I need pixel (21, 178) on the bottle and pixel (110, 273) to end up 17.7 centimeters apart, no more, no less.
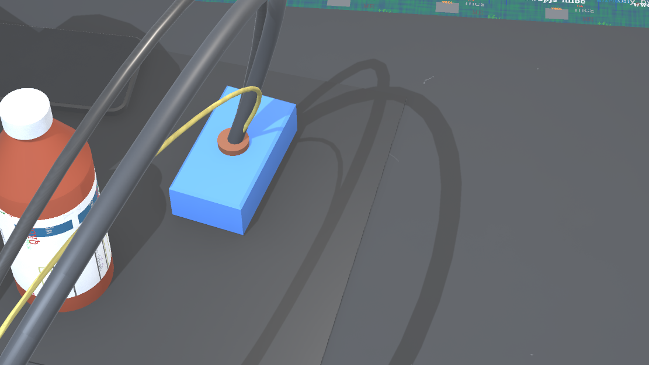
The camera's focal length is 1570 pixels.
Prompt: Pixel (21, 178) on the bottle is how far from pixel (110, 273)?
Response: ~12.8 centimeters

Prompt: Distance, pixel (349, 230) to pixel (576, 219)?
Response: ~15.7 centimeters

